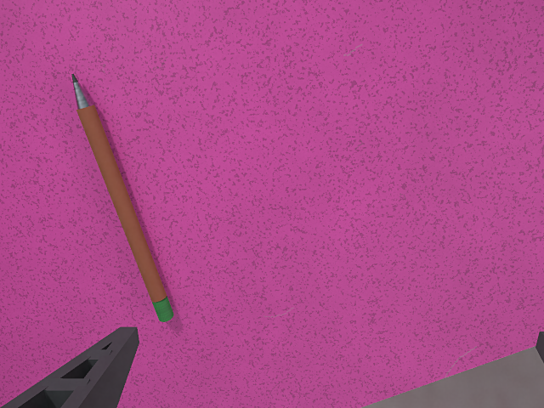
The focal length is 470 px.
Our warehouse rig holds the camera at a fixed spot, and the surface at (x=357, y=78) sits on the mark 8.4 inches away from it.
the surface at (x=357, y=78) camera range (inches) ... 8.4
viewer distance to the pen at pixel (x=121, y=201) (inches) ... 9.2
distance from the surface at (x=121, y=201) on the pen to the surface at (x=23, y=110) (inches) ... 2.5
